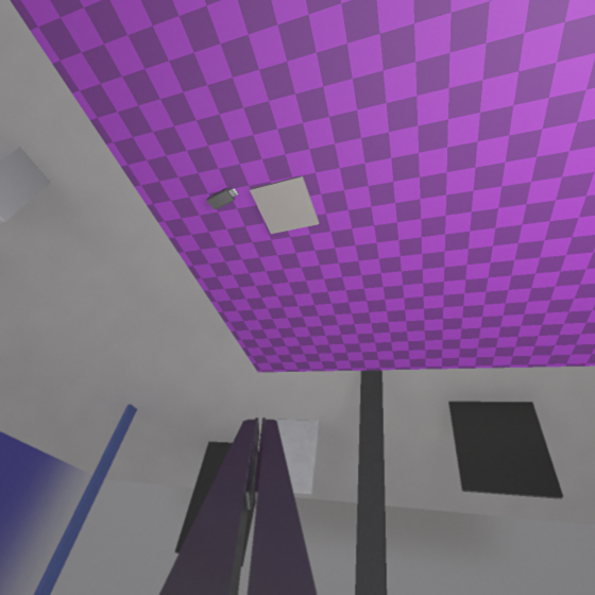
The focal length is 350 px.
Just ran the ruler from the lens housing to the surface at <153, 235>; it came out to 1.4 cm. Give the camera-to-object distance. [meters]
I think there's been a mix-up: it looks like 1.426 m, not 1.4 cm.
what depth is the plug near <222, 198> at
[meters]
The plug near <222, 198> sits about 0.356 m away.
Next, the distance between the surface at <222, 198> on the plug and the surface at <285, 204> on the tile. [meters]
approx 0.064 m
